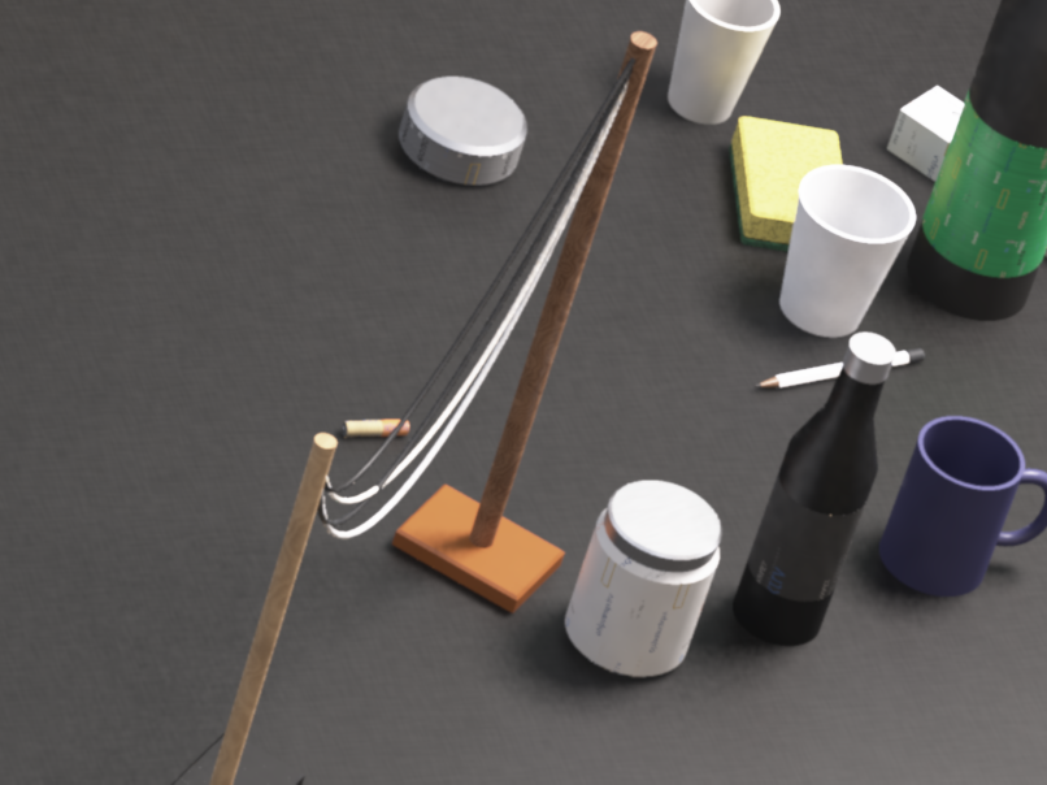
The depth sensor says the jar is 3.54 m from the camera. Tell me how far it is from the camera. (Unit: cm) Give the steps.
Distance from the camera = 354.0 cm (given)
No estimate is needed, so the answer is 354.0 cm.
